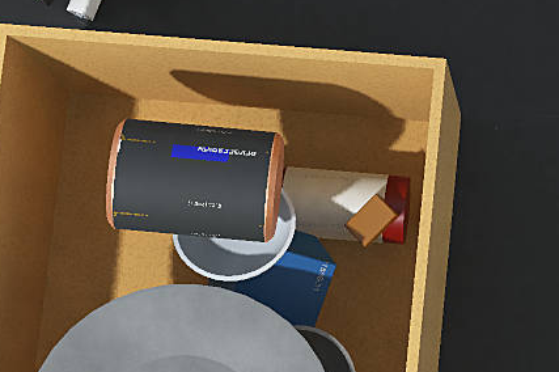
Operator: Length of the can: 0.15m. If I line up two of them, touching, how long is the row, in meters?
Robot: That comes to 0.3m.
